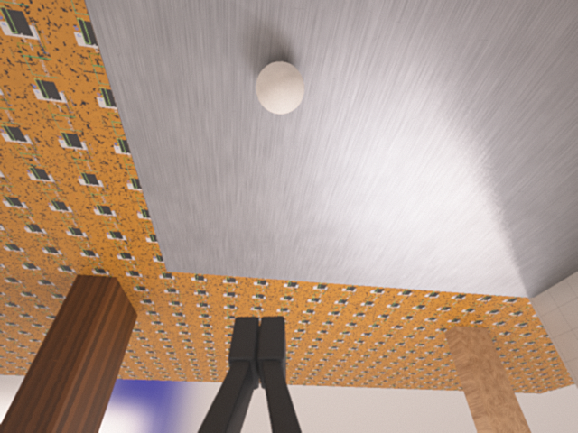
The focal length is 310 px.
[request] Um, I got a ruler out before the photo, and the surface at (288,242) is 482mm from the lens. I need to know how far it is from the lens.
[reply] 482mm
